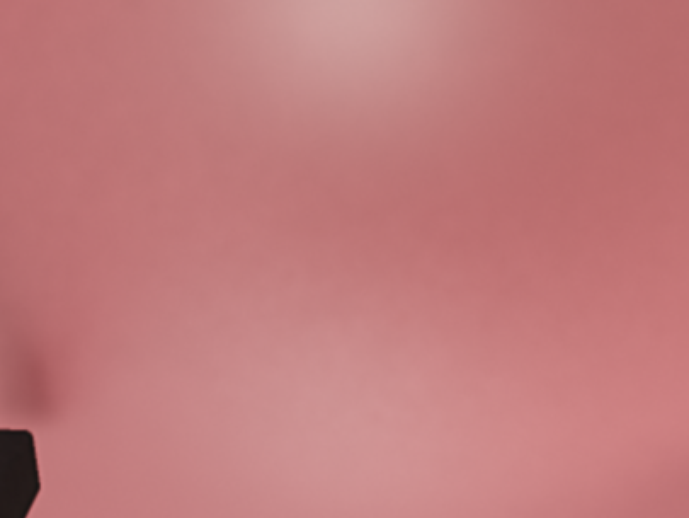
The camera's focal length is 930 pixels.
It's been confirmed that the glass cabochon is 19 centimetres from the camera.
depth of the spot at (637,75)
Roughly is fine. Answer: Roughly 11 centimetres.
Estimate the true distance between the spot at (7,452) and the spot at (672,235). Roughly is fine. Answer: Roughly 9 centimetres.
